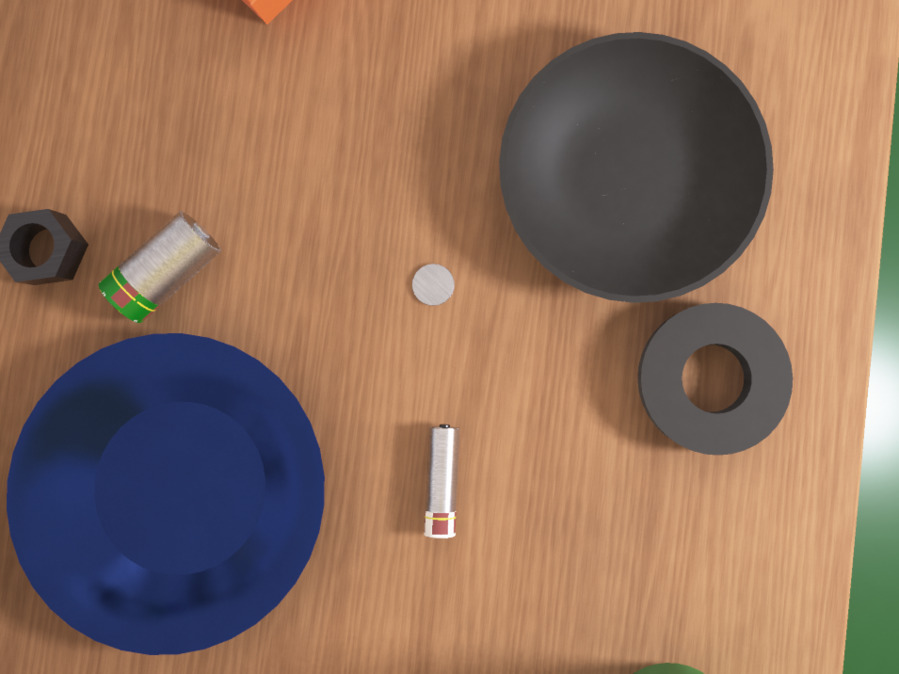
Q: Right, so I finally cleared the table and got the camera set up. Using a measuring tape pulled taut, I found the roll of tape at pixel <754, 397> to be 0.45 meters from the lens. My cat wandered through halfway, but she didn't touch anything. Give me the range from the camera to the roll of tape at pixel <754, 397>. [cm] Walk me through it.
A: Distance from the camera = 45.0 cm (as stated)
No estimate is needed, so the answer is 45.0 cm.
